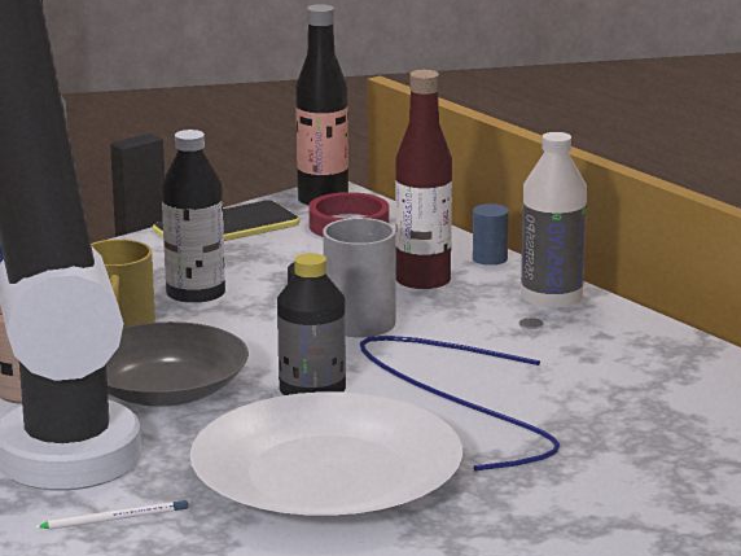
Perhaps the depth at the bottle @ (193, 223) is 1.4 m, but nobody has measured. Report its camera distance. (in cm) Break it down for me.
Actual size ≈ 6.2 cm
Edges: (162, 217), (222, 215)
Size in pixels = √((222 − 162)² + (217 − 215)²) = 60 px
Focal length ≈ 2240 px
Depth = focal length × actual size / size in pixels = 2240 × 6.2 / 60 = 231.5 cm
